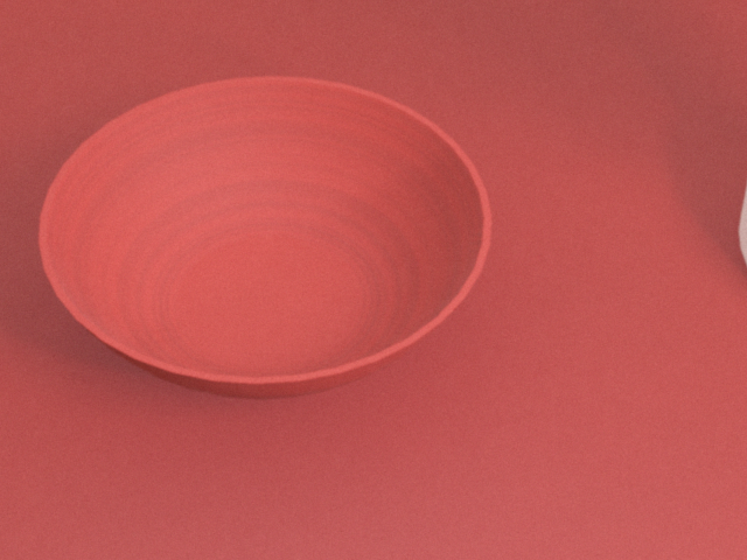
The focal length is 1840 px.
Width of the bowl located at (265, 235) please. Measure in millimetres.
Something like 182 mm.

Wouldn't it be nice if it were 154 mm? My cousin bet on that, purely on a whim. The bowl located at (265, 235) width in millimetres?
About 182 mm.

